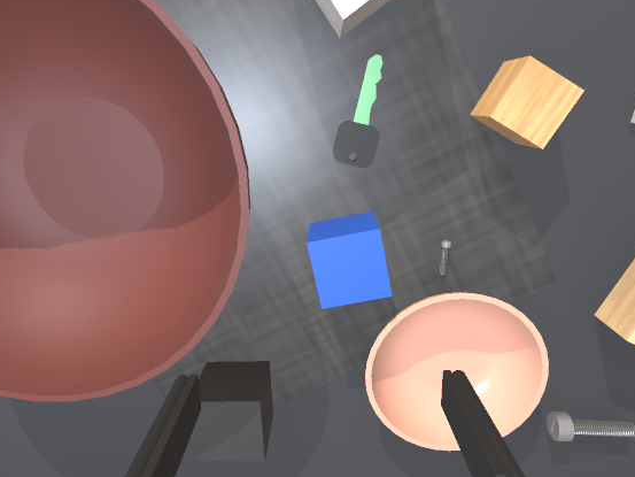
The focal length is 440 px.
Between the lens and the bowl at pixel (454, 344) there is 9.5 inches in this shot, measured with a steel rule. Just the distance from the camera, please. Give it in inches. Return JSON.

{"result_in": 9.5}

